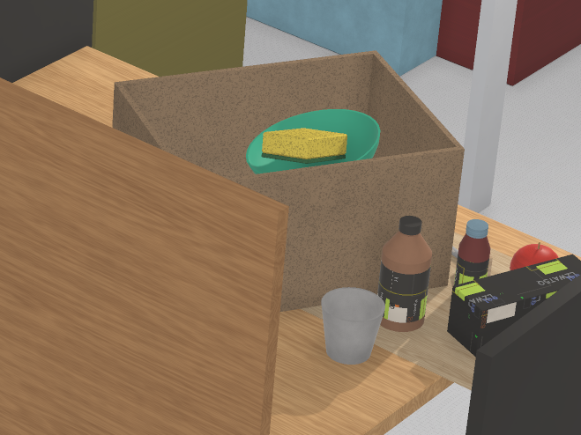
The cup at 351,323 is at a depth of 3.45 metres.
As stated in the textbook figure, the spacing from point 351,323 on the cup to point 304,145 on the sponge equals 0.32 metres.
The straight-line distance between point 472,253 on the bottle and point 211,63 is 2 metres.
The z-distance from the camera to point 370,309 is 3.83 metres.
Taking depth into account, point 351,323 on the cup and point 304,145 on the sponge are 0.32 metres apart.
